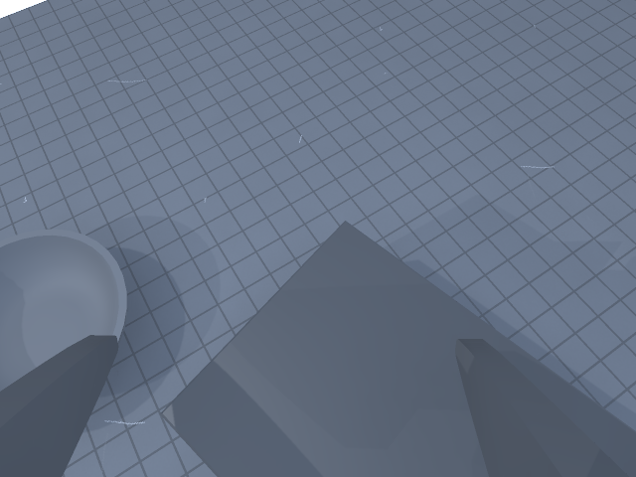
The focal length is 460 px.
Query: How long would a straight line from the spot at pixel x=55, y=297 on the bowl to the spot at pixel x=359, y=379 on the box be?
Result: 0.142 m.
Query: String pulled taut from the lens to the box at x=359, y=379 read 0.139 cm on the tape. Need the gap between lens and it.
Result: I think there's been a mix-up: it looks like 0.139 m, not 0.139 cm.
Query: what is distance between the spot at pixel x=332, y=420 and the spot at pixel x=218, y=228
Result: 0.115 m.
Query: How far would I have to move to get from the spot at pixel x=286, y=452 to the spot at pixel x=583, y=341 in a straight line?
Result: 0.132 m.
